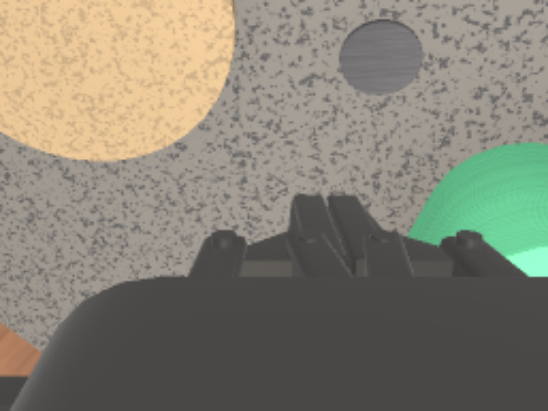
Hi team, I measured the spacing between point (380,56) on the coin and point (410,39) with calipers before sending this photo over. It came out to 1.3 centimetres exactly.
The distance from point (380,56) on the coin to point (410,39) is 1.3 centimetres.
